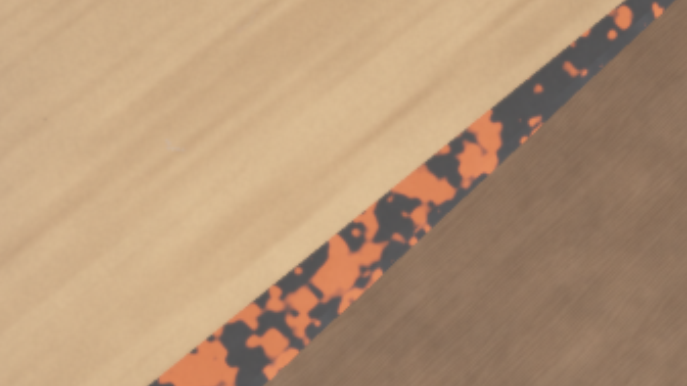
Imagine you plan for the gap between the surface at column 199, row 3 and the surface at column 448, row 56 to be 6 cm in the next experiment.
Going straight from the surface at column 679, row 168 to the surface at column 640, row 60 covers 10 cm.
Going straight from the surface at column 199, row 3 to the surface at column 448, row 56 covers 4 cm.
